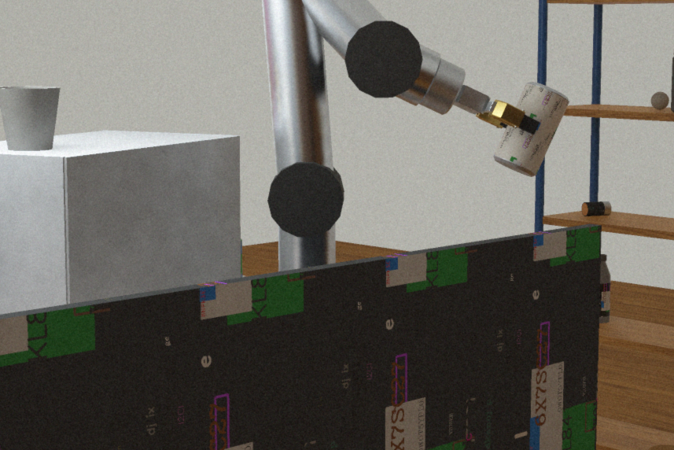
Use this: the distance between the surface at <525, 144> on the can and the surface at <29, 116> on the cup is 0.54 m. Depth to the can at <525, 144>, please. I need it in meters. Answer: 1.64
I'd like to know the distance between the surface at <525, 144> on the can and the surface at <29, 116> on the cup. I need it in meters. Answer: 0.54
